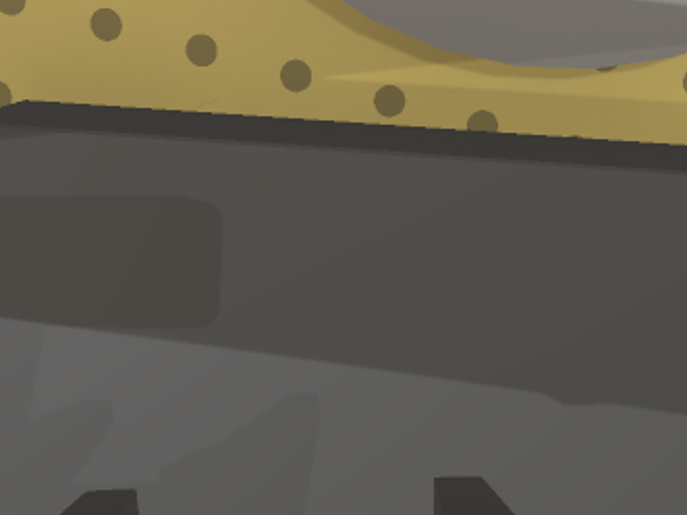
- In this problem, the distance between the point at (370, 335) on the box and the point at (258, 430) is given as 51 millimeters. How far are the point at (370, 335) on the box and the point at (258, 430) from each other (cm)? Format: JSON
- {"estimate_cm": 5.1}
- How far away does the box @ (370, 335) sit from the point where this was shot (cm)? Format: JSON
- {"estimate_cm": 31.6}
